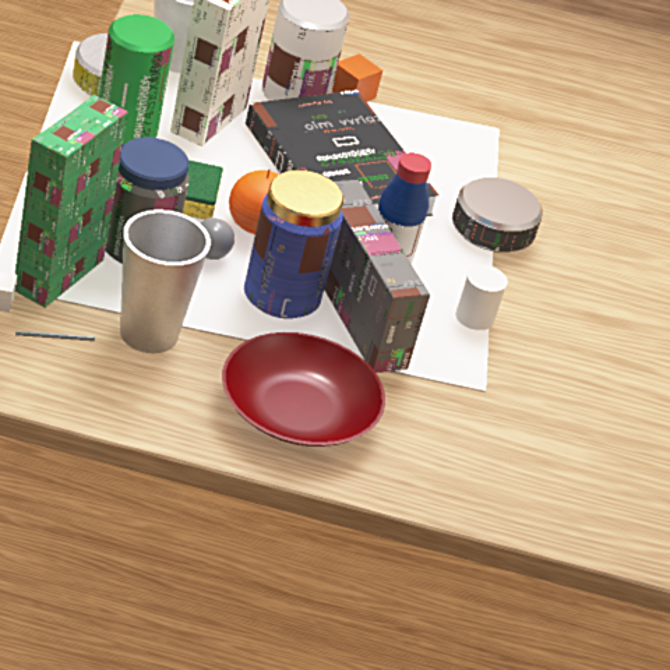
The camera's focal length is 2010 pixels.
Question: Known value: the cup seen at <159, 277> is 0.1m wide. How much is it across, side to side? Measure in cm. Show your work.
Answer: Real size ≈ 10.0 cm (as stated)
So the width is 10.0 cm.
